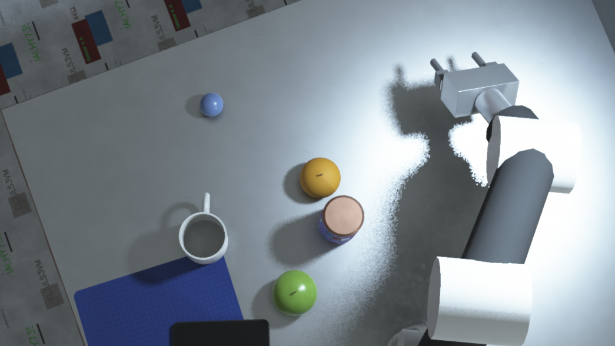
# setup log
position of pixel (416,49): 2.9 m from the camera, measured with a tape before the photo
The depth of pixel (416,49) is 2.9 m.
